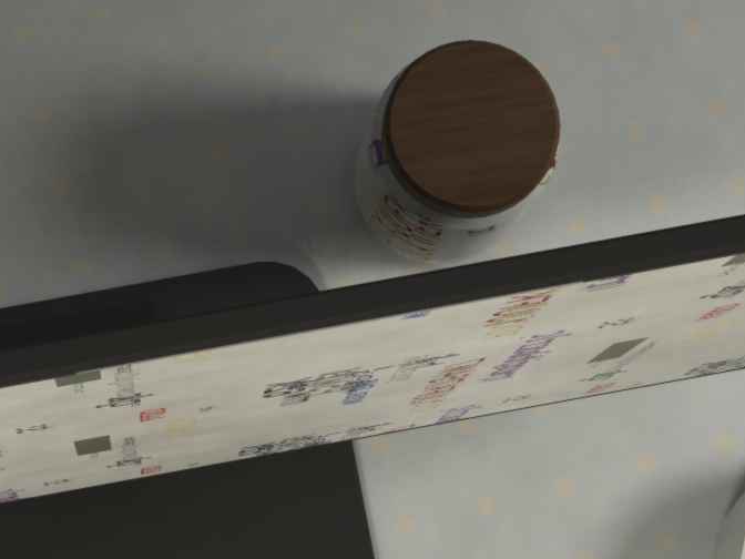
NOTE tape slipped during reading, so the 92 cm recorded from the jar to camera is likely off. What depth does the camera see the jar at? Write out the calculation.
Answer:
Physical span ≈ 7.4 cm
Endpoints: (372, 116), (543, 189)
Span in the image = √((543 - 372)² + (189 - 116)²) = 186 px
Focal length ≈ 2200 px
Depth = focal length × physical span / span in the image = 2200 × 7.4 / 186 = 87.5 cm
